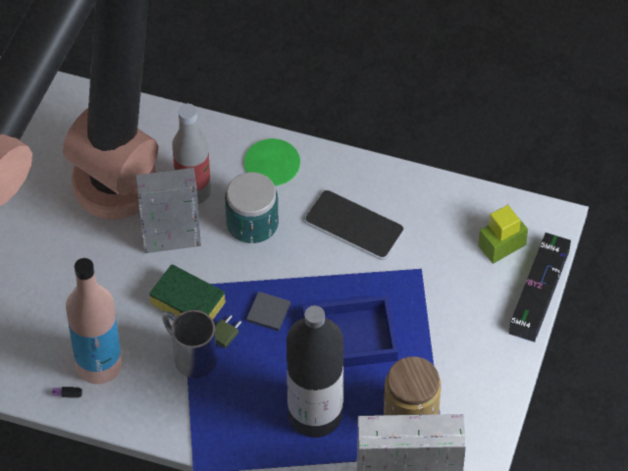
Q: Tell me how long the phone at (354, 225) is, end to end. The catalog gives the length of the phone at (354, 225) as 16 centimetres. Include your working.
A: Real span = 16.0 cm (given)
Answer: 16.0 cm
